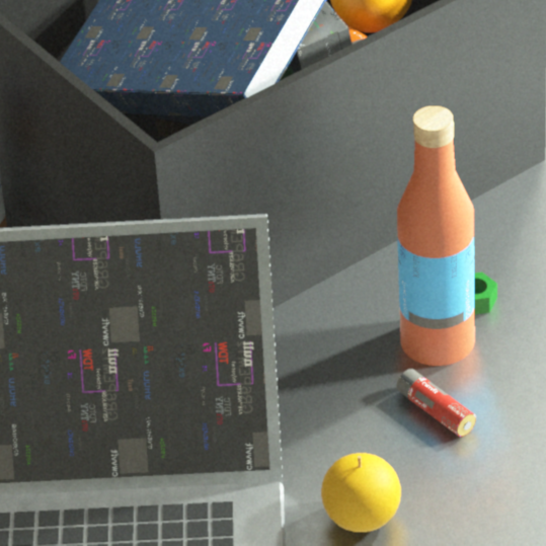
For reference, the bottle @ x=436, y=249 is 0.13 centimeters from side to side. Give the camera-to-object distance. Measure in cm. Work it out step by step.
0.13 centimeters can't be right, so I'll go by the picture.
True size ~ 5.9 cm
Opposite edges: (397, 236), (473, 236)
Apparent size = 473 - 397 = 76 px
Focal length ~ 2830 px
Depth = focal length * true size / apparent size = 2830 * 5.9 / 76 = 219.7 cm
